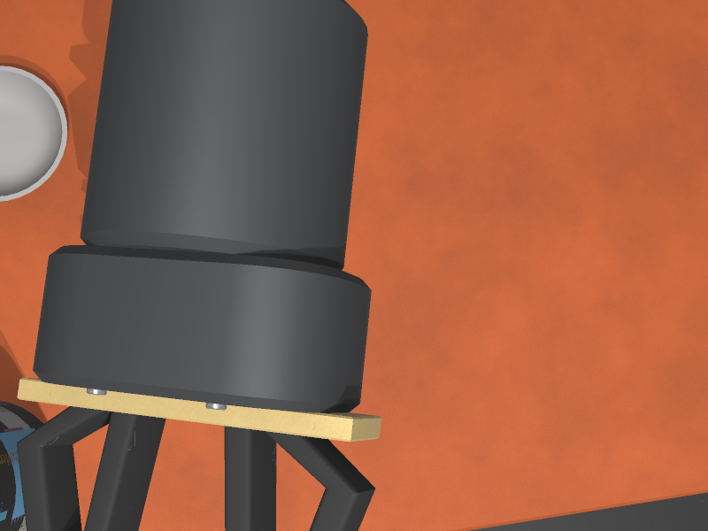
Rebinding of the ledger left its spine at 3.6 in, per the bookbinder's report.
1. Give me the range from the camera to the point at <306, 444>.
9.2 in
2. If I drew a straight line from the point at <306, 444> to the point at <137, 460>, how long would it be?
2 in
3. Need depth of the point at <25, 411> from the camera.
21.3 in
